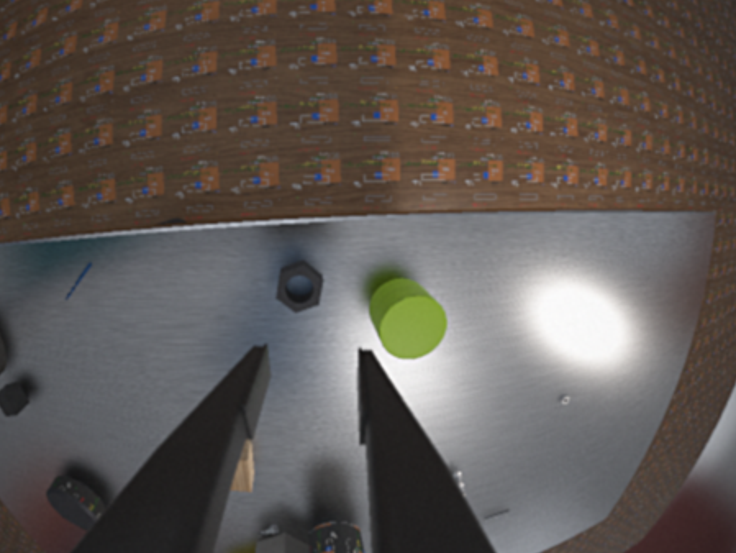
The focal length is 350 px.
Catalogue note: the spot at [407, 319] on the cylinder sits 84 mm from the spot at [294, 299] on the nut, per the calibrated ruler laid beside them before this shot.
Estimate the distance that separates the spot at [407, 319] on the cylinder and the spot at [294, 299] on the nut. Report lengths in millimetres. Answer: 84 mm.
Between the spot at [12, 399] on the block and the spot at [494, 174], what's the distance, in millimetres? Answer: 1241 mm.
